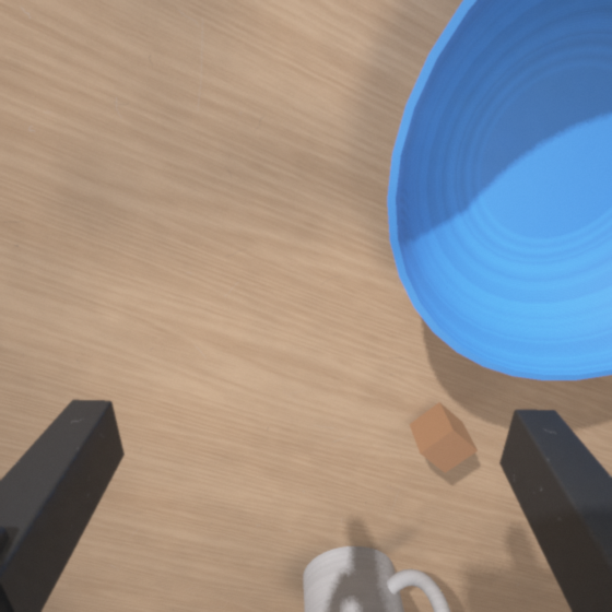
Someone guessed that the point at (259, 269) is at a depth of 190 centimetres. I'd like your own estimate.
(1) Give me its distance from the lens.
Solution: 22 centimetres
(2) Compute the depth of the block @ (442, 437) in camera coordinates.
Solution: 24.7 centimetres
